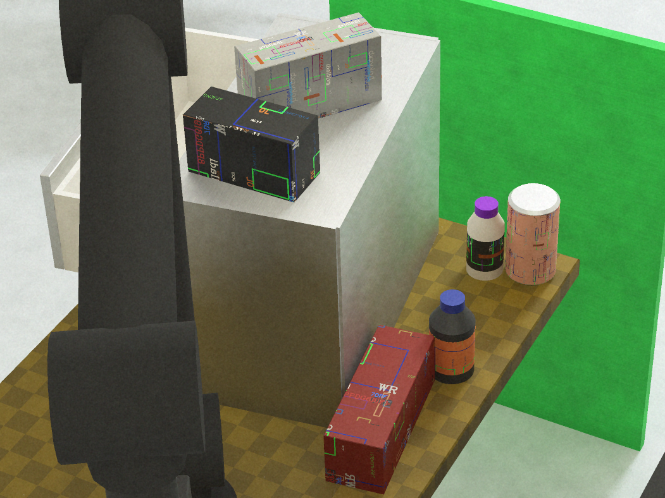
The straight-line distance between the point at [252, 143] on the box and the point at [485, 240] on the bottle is 0.5 m.
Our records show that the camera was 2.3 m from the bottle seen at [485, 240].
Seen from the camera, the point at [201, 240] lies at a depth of 2 m.
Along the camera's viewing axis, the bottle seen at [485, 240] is 2.3 m out.
